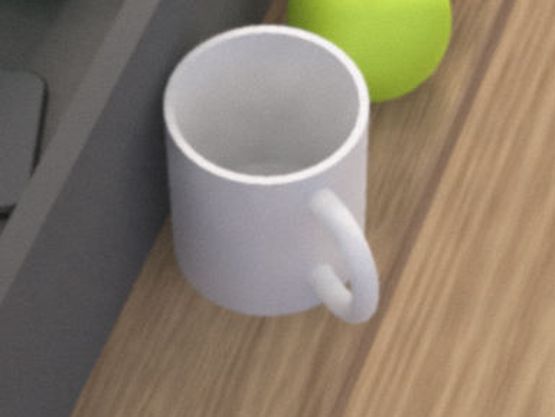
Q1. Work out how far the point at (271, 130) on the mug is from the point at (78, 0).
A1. 12 cm

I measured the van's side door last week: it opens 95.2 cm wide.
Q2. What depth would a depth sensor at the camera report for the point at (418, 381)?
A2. 194.9 cm

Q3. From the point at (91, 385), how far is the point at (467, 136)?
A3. 118.1 cm

